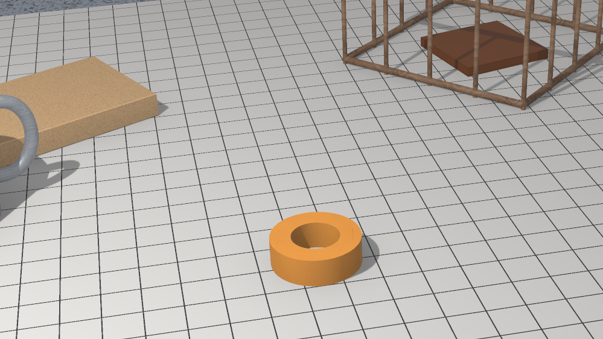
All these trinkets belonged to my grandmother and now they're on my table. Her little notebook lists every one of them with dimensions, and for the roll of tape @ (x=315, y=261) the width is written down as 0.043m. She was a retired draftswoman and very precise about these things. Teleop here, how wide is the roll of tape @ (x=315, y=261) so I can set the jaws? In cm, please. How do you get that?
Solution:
True span = 4.3 cm (your figure)
So the width is 4.3 cm.
